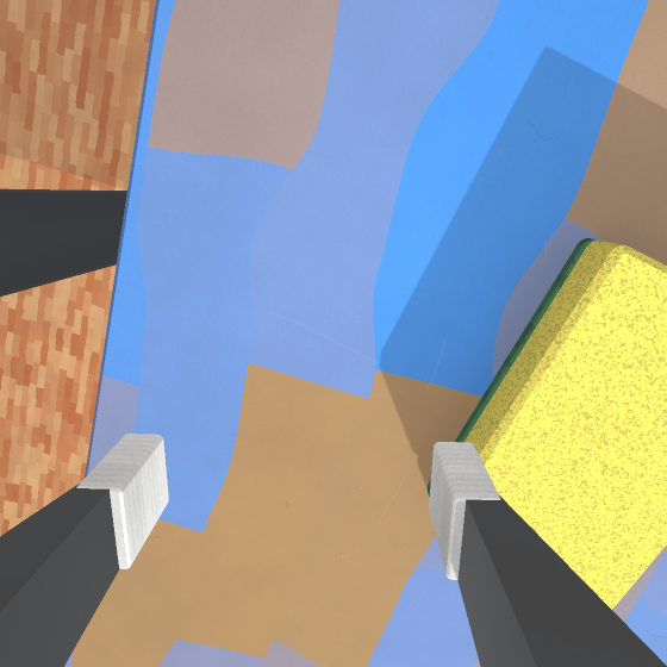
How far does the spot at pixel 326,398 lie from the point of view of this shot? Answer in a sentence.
The camera is 174 millimetres from the spot at pixel 326,398.
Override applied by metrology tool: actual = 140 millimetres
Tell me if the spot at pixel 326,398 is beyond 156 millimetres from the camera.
no
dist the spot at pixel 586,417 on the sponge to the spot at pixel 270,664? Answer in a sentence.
It comes to 135 millimetres.
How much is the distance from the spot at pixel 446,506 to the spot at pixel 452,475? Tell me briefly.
5 millimetres
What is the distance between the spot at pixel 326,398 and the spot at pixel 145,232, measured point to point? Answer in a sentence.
It comes to 67 millimetres.
